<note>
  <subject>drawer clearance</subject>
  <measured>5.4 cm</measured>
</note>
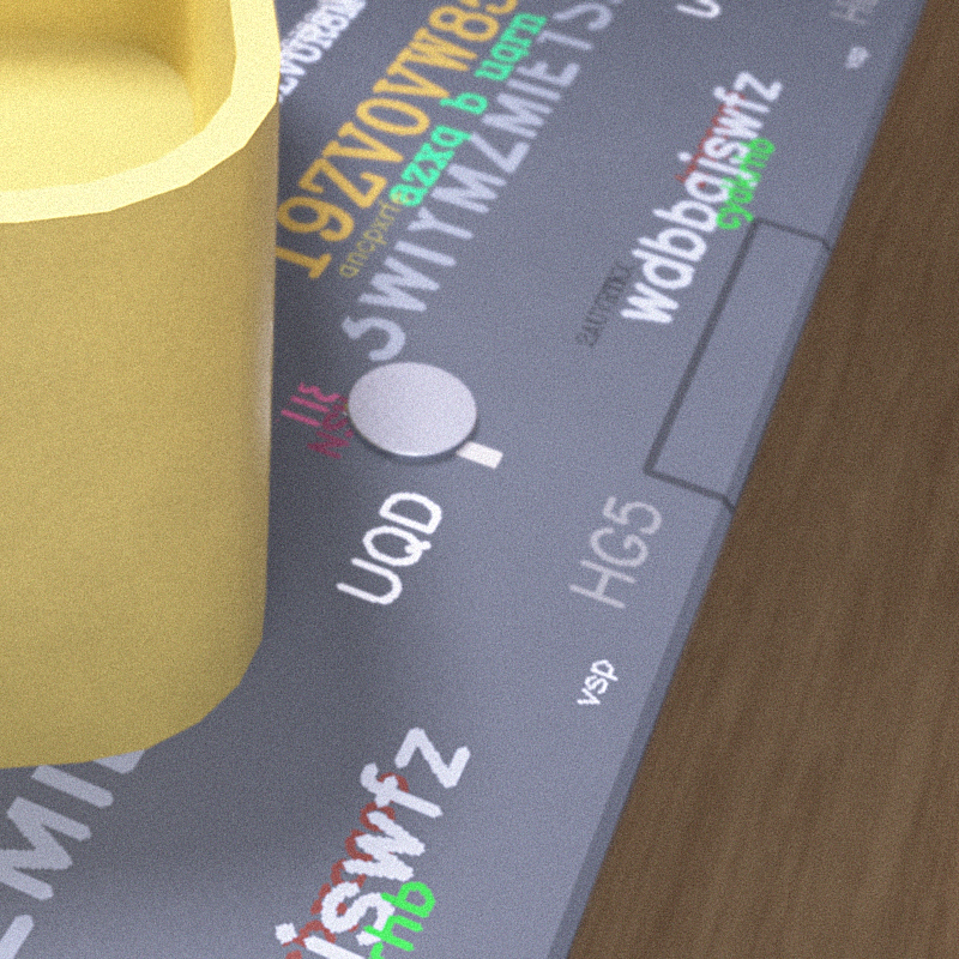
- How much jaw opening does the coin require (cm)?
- 2 cm.
